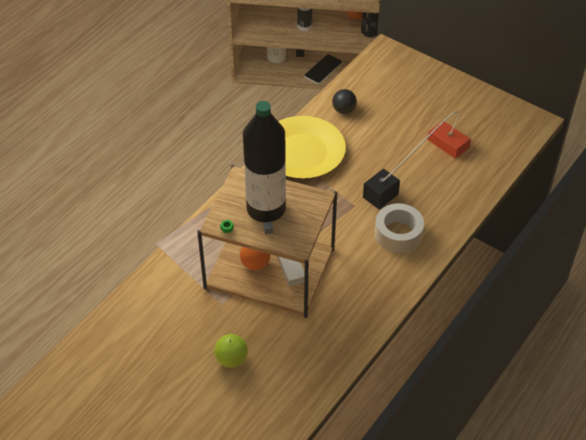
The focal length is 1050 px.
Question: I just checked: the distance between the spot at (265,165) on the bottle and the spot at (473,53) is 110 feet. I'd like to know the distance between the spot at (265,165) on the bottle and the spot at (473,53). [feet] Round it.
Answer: Roughly 3 feet. The 110 feet figure must have the wrong number or unit.

